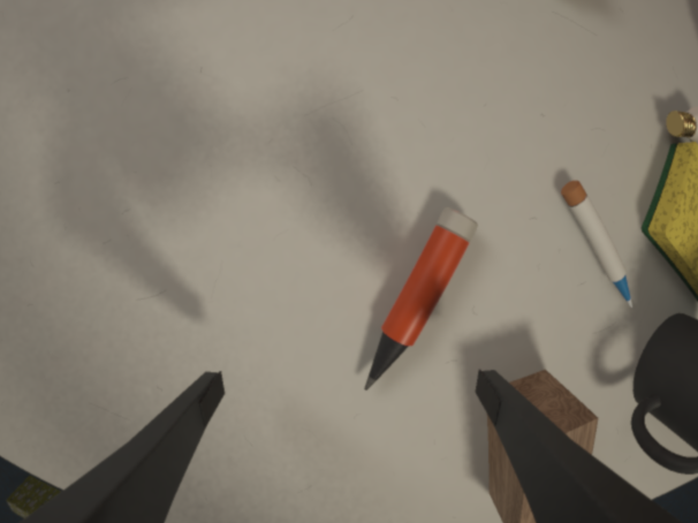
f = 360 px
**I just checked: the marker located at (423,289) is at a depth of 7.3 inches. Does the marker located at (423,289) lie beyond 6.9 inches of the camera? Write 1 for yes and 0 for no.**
1

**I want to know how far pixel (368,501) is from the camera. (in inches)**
9.4

